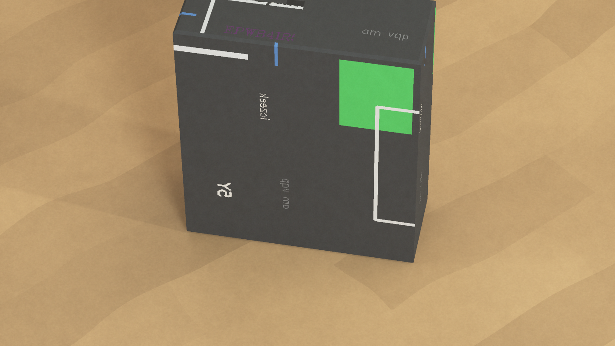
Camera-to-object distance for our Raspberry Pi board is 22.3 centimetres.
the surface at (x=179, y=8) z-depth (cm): 72.3
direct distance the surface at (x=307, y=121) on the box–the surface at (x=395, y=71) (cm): 3.3
